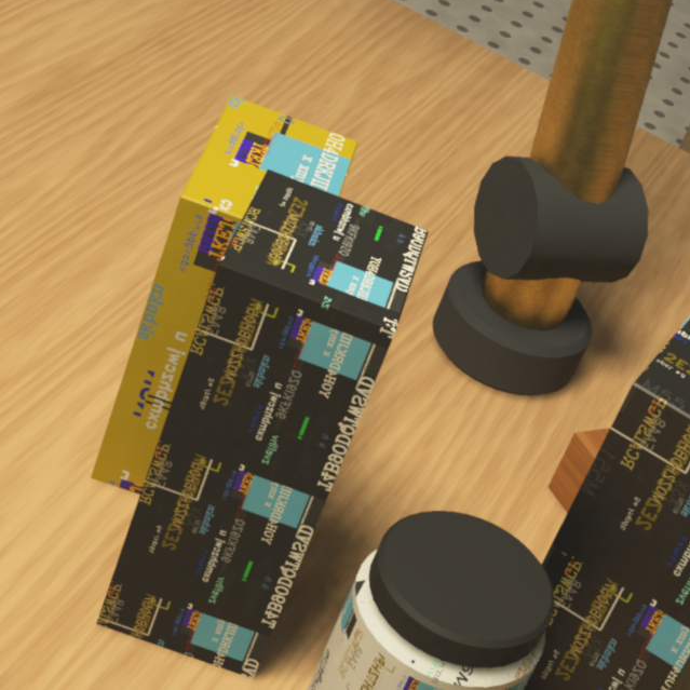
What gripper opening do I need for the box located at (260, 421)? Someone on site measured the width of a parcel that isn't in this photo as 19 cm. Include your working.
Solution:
Distance ≈ 69.6 cm
Edges: (175, 393), (343, 458)
Apparent size = √((343 - 175)² + (458 - 393)²) = 180 px
Focal length ≈ 1810 px
Real size = distance × apparent size / focal length = 69.6 × 180 / 1810 = 6.9 cm
